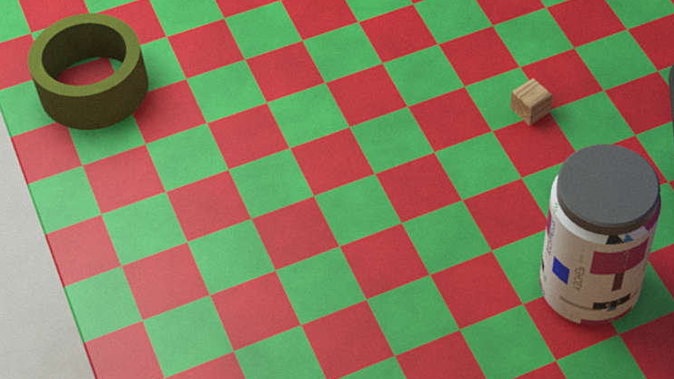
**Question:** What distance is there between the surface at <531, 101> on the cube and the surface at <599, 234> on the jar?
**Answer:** roughly 244 mm

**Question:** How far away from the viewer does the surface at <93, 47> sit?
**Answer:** roughly 1287 mm

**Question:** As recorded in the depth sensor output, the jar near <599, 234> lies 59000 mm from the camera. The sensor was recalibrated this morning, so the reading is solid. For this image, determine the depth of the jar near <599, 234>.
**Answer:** I think there's been a mix-up: it looks like 993 mm, not 59000 mm.

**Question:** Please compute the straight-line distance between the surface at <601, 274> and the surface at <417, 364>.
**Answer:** roughly 169 mm

